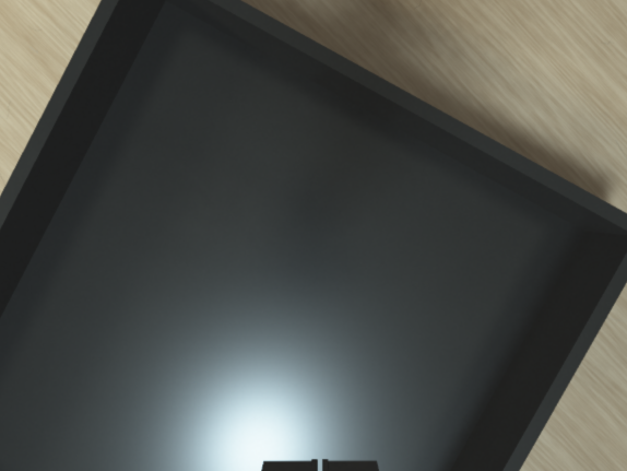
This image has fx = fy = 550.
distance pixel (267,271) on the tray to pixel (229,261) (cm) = 1.8
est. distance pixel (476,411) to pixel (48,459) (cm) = 20.5
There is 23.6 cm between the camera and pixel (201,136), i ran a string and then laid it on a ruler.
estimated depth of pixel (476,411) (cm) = 24.3
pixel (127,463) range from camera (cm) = 24.3
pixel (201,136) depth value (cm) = 23.6
